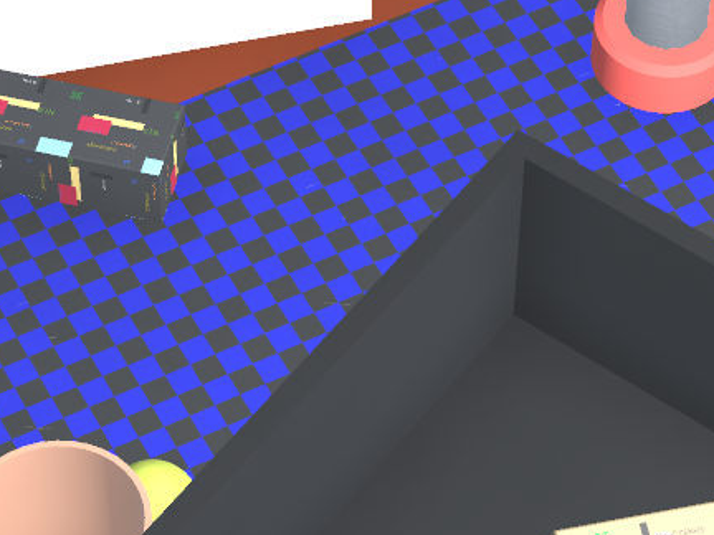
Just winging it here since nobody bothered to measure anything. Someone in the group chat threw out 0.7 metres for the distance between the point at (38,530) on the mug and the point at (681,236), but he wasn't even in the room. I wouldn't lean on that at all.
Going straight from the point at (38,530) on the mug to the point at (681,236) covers 0.3 metres.
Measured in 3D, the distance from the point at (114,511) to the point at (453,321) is 0.2 metres.
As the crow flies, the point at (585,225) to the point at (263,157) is 0.2 metres.
